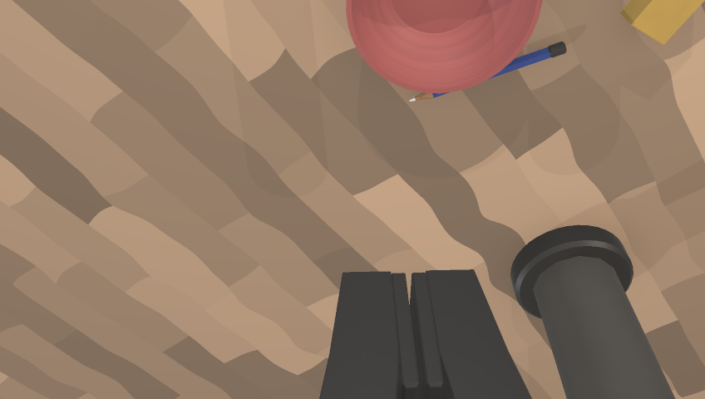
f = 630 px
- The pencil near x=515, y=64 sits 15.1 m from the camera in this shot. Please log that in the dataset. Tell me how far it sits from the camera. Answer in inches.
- Roughly 15.1 inches. The 15.1 m figure must have the wrong number or unit.
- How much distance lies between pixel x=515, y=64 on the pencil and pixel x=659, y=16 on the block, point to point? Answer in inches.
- My estimate is 3.2 inches.
